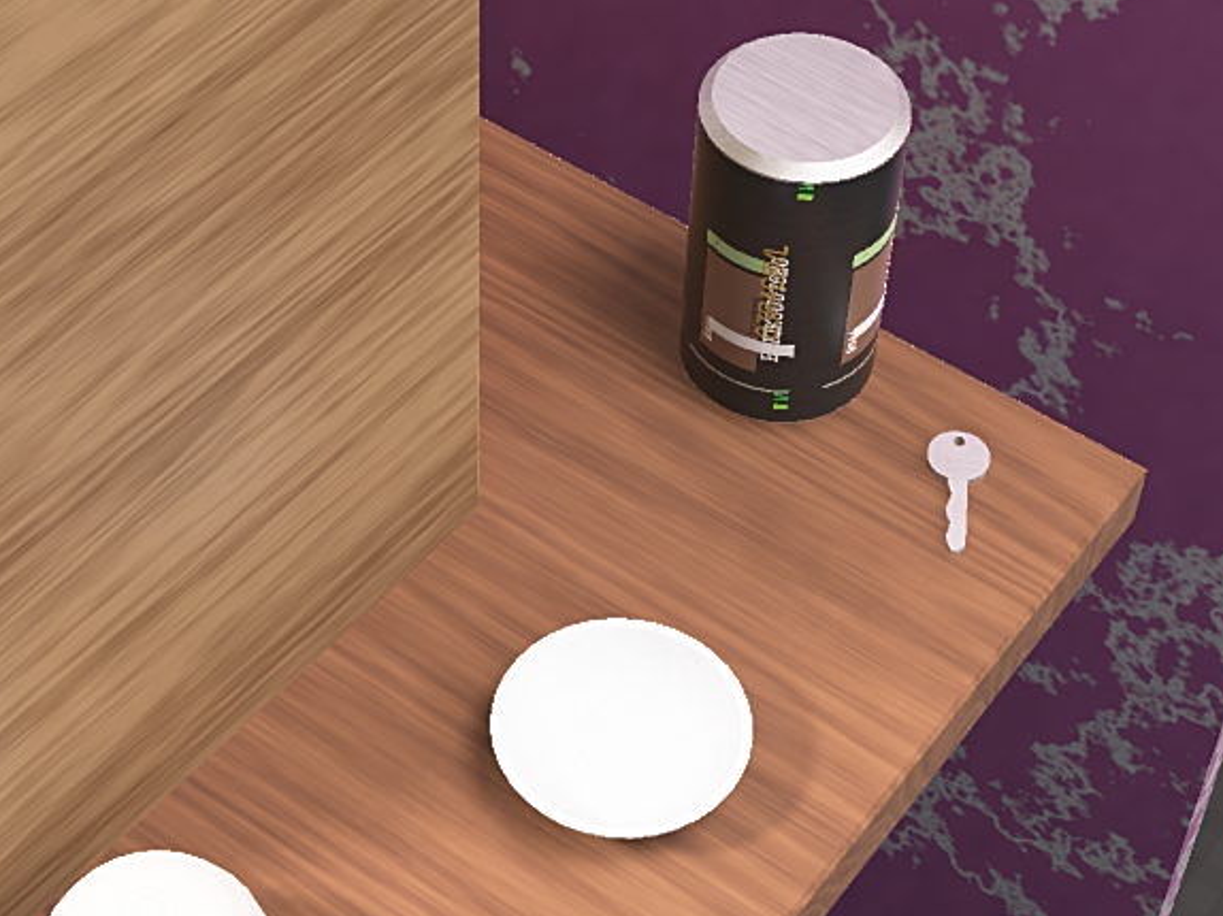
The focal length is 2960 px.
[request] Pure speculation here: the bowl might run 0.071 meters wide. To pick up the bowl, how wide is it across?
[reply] Roughly 0.078 meters.
